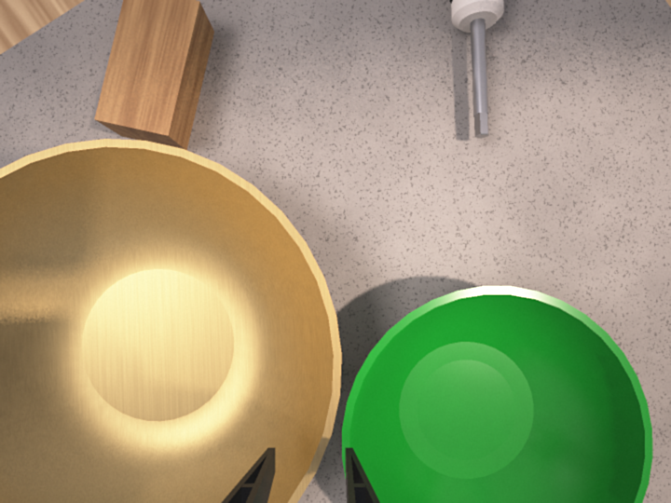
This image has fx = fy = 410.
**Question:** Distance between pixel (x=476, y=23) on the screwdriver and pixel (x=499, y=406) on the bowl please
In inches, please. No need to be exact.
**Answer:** 7 inches

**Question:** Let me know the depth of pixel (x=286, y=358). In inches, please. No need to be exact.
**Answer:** 7 inches

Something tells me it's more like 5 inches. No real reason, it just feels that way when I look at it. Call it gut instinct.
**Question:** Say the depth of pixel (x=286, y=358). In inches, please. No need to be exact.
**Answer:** 7 inches

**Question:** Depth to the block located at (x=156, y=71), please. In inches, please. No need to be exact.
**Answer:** 7 inches

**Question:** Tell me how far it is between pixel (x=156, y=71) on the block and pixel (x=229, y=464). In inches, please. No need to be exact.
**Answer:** 7 inches

